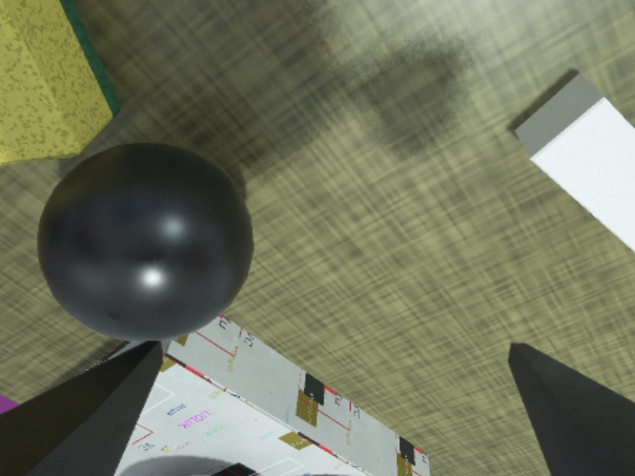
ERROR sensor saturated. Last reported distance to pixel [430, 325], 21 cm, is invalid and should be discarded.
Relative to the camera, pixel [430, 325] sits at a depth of 23.6 cm.
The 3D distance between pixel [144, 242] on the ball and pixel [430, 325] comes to 14.7 cm.
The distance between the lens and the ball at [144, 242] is 13.9 cm.
